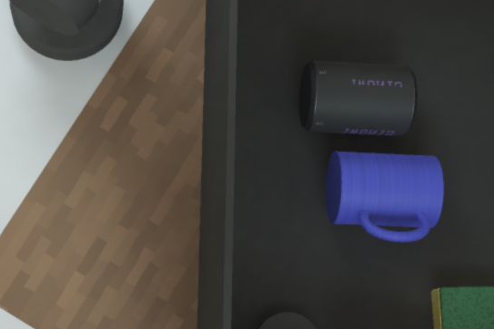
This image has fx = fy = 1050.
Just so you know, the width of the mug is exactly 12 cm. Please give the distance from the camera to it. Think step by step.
True size ≈ 12.0 cm (your figure)
Edge pixels: (326, 194), (442, 200)
Apparent size = √((442 − 326)² + (200 − 194)²) = 116 px
Distance = focal length × true size / apparent size = 1050 × 12.0 / 116 = 108.6 cm
